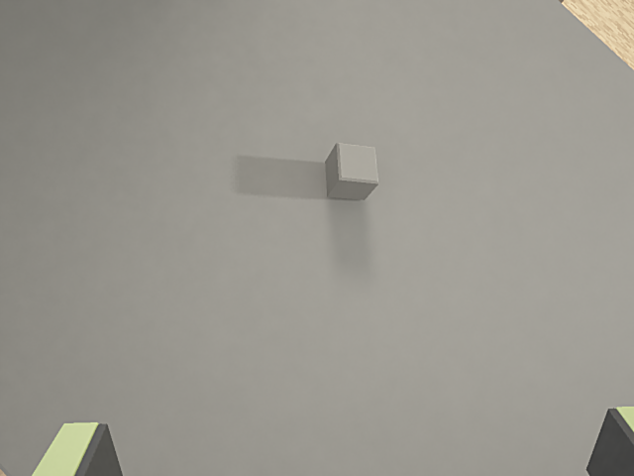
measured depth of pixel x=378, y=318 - 33.7 cm.
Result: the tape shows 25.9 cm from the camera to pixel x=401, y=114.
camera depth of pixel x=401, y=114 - 25.9 cm.
